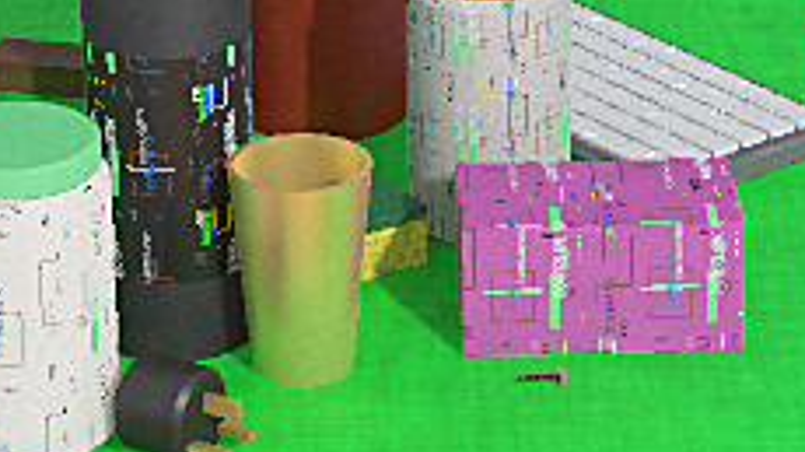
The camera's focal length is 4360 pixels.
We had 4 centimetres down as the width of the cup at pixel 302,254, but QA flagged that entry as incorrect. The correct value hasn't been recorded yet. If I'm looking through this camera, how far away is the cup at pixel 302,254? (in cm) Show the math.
True size: about 5.5 cm
Edge pixels: (239, 261), (362, 261)
Size in pixels = 362 - 239 = 123 px
Distance from the camera = focal length * true size / size in pixels = 4360 * 5.5 / 123 = 195.0 cm
